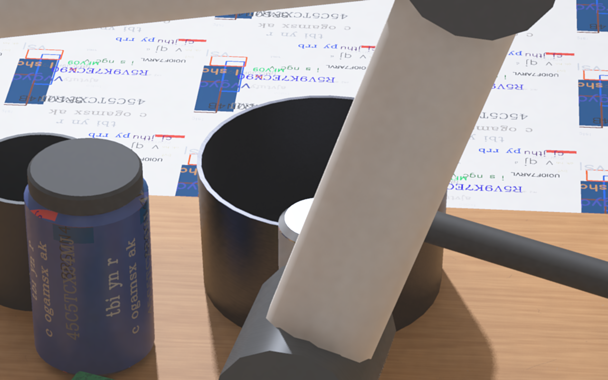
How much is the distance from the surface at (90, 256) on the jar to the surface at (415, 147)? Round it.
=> About 0.4m.
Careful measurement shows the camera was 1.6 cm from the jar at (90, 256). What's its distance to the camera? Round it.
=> About 1.6m, going by the photo. Is 1.6 cm a typo?
